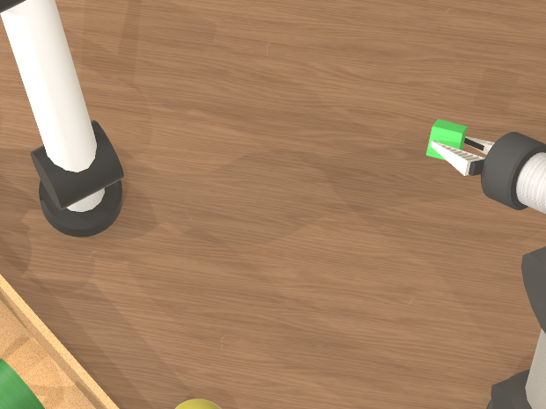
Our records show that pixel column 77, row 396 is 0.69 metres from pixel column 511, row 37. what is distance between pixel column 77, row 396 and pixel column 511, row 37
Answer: 0.69 metres
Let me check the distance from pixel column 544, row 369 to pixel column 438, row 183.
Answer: About 0.4 metres
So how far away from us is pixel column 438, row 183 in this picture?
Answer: About 2.37 metres
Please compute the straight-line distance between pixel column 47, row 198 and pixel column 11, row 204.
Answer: About 0.06 metres
